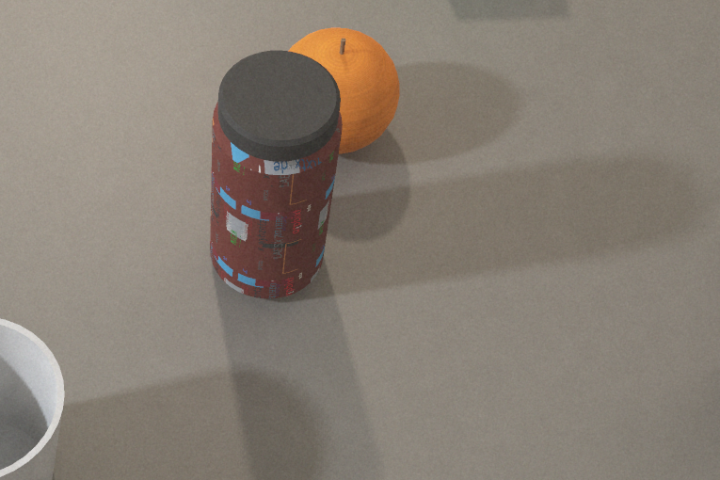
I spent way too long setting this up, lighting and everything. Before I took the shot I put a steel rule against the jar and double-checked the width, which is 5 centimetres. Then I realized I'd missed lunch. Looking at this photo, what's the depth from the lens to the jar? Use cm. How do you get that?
Physical span = 5.0 cm (from the question)
Opposite edges: (212, 170), (334, 178)
Span in the image = sqrt((334 - 212)^2 + (178 - 170)^2) = 122 px
Focal length: about 1420 px
Distance from the camera = focal length * physical span / span in the image = 1420 * 5.0 / 122 = 58.2 cm
